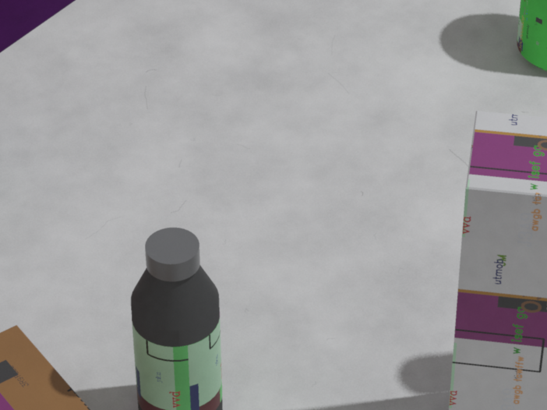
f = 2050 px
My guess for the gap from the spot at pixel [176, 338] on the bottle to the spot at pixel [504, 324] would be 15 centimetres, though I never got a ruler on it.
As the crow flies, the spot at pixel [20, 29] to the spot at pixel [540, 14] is 168.8 centimetres.
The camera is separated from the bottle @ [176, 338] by 114 centimetres.
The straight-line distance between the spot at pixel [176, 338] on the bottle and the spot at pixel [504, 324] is 18.3 centimetres.
